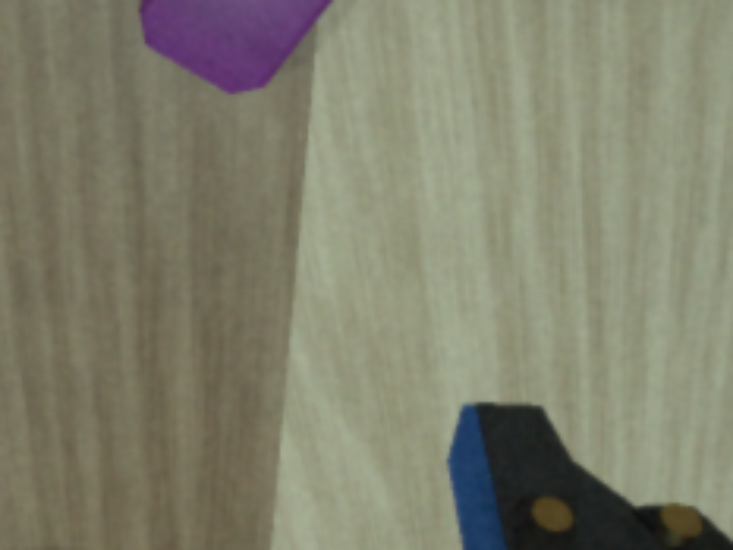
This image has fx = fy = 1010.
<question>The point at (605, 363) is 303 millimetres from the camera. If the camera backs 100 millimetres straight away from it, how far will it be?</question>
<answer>That comes to 403 millimetres.</answer>
